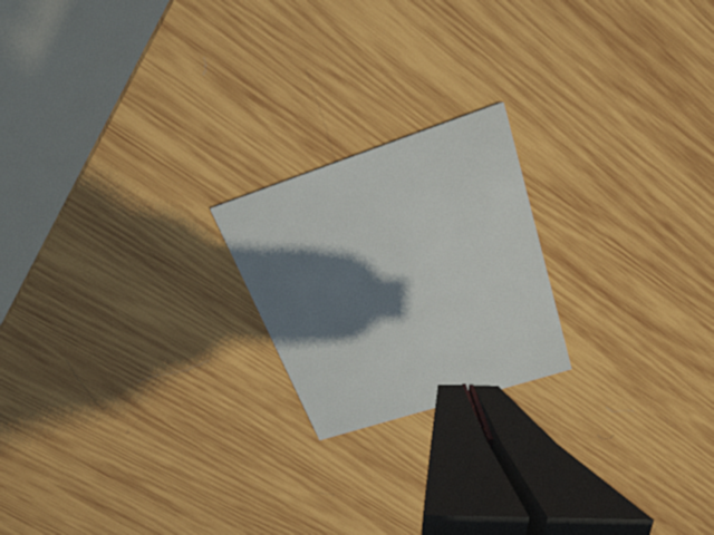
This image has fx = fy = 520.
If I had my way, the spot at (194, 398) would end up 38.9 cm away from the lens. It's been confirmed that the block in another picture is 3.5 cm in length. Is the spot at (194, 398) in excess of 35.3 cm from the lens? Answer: no
